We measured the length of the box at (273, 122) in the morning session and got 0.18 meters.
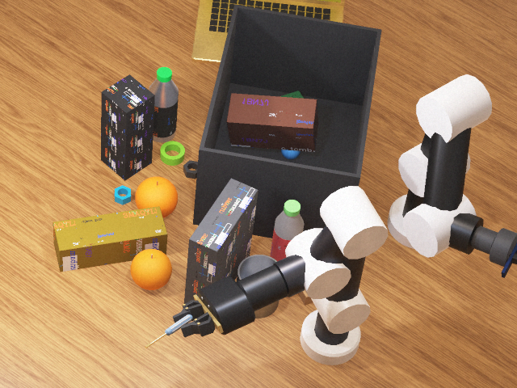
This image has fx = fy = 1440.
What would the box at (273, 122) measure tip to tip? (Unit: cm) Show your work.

Real size ≈ 18.0 cm (from the question)
Answer: 18.0 cm
